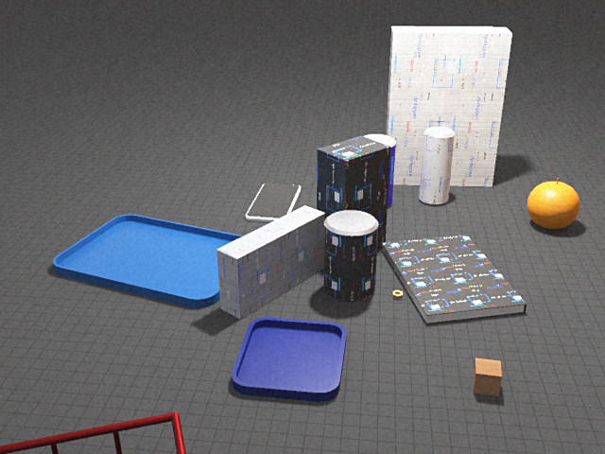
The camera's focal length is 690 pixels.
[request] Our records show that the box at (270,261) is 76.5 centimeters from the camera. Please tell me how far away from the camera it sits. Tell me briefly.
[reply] It's 76.5 centimeters away.
